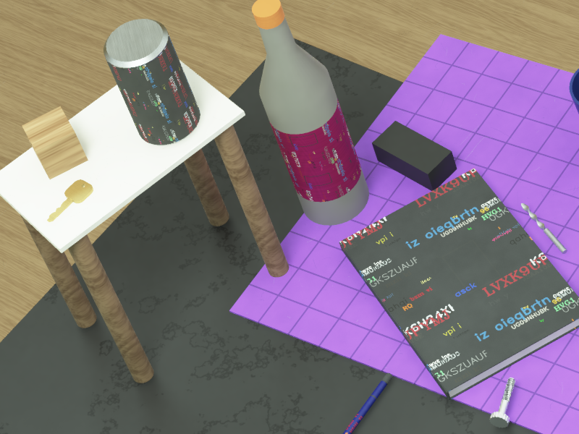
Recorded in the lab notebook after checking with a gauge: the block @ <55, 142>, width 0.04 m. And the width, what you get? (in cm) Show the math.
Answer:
Physical size ≈ 4.0 cm (your figure)
Answer: 4.0 cm
